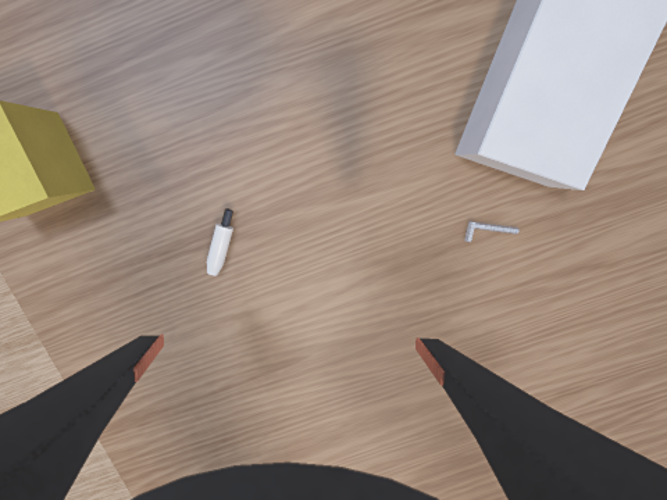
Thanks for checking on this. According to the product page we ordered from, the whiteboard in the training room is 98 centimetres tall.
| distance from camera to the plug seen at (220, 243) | 22 centimetres. |
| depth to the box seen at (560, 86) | 20.7 centimetres. |
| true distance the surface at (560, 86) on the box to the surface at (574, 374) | 19.8 centimetres. |
